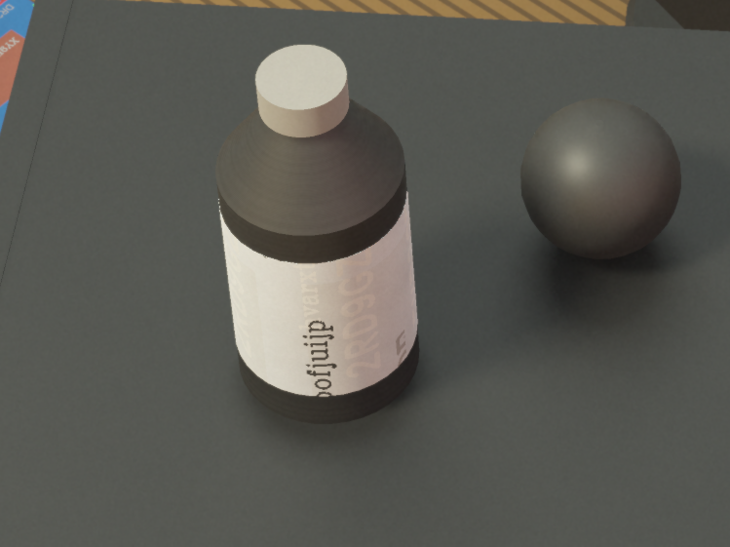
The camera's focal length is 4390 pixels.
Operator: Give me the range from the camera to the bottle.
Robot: Around 4.8 feet
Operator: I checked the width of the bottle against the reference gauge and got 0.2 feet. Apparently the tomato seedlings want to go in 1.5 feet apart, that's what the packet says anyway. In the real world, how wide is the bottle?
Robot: 0.2 feet
